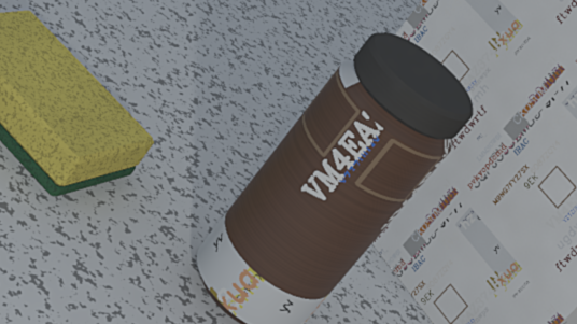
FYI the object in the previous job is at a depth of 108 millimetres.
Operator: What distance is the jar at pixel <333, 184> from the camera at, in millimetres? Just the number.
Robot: 574
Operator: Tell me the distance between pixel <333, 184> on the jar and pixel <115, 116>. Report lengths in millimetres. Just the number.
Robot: 126
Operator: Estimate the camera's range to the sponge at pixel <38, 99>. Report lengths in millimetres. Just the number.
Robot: 611
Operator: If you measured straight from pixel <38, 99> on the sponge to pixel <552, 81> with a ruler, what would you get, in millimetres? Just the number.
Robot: 261
